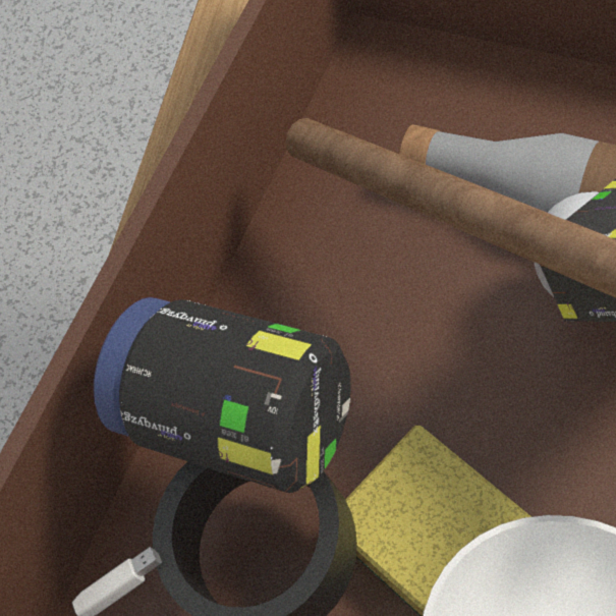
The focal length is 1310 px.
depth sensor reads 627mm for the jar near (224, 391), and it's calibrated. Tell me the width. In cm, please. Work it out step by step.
Depth ≈ 62.7 cm (from the question)
Edge pixels: (200, 464), (243, 315)
Apparent span = sqrt((243 - 200)^2 + (464 - 315)^2) = 155 px
True span = depth * apparent span / focal length = 62.7 * 155 / 1310 = 7.4 cm
